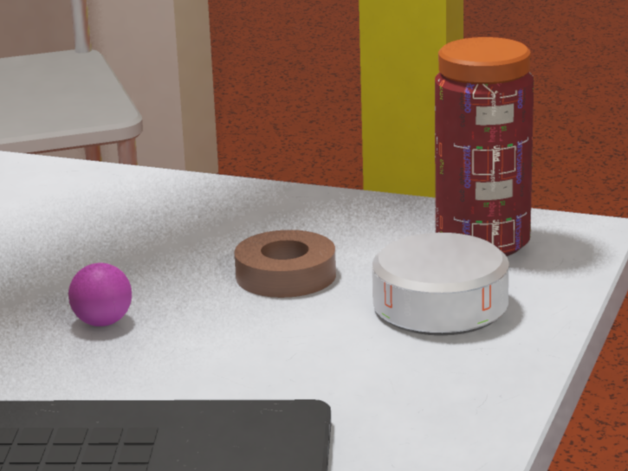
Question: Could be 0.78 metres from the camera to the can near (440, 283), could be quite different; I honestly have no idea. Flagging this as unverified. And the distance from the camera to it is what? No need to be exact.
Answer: 0.94 metres.

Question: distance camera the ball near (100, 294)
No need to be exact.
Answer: 0.96 metres.

